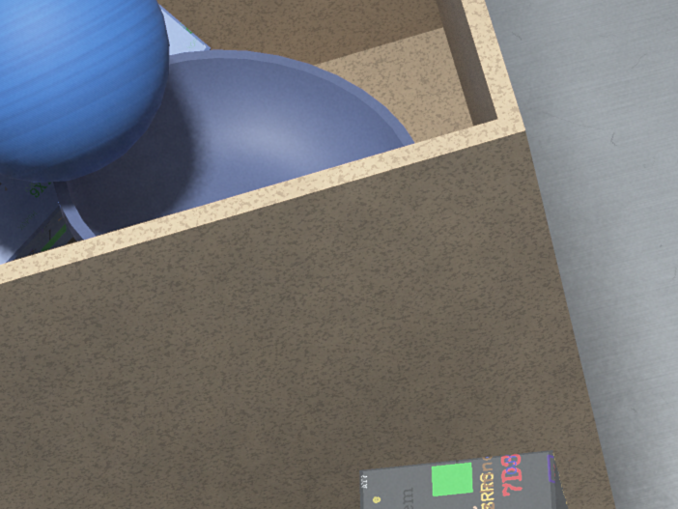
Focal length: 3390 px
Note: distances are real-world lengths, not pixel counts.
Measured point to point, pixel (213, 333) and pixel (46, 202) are 119mm apart.
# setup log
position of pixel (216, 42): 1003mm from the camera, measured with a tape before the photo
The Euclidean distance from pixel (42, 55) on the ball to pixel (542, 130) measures 248mm.
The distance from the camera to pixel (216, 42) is 1003mm.
